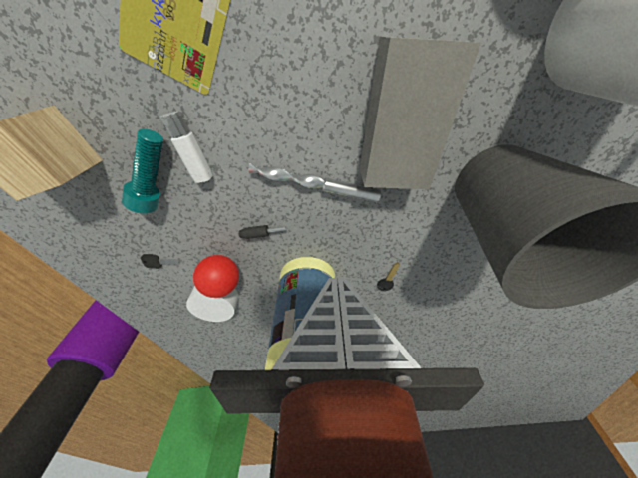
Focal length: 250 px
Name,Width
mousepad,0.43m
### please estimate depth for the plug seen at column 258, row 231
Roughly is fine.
0.23m

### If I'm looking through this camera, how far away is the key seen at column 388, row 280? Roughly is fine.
0.29m

